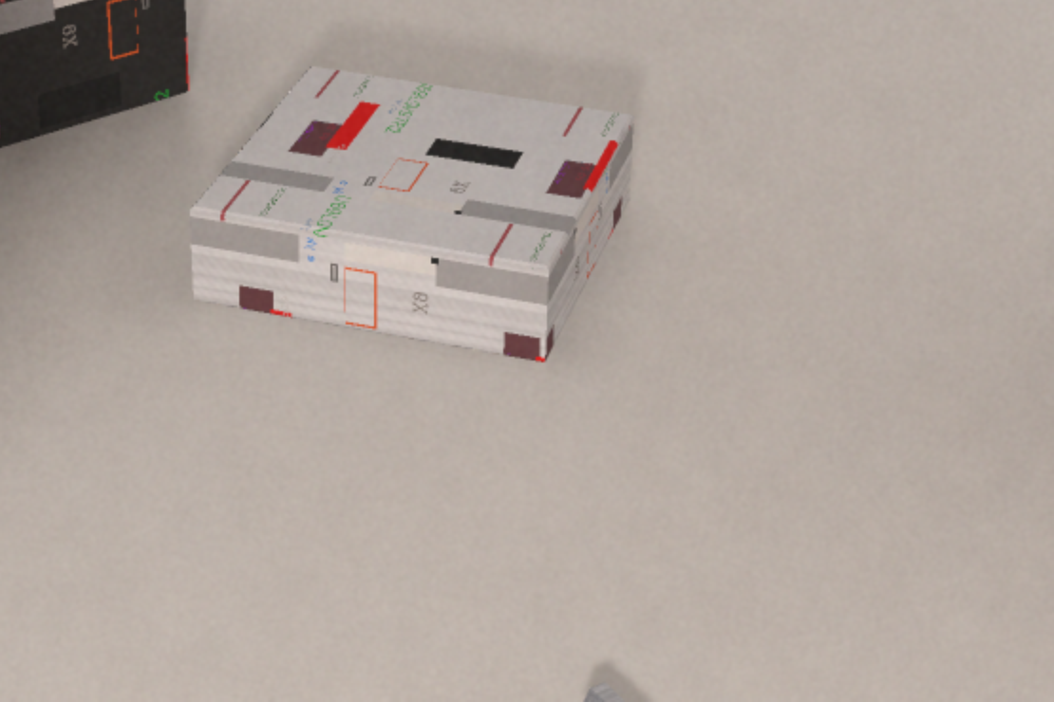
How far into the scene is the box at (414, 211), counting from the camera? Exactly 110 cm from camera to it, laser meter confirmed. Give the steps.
Depth = 110.0 cm (your figure)
There's nothing to calculate: the depth is 110.0 cm.
